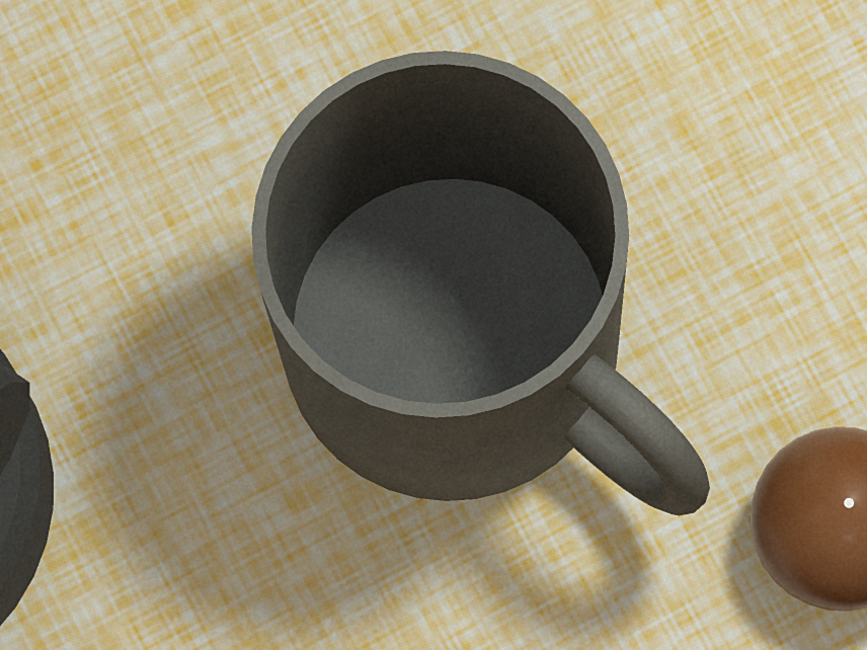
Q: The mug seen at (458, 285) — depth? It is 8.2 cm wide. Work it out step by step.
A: Physical size = 8.2 cm (given)
Edges: (282, 361), (626, 260)
Size in the image = √((626 − 282)² + (361 − 260)²) = 359 px
Focal length ≈ 3980 px
Distance = focal length × physical size ÷ size in the image = 3980 × 8.2 ÷ 359 = 90.9 cm
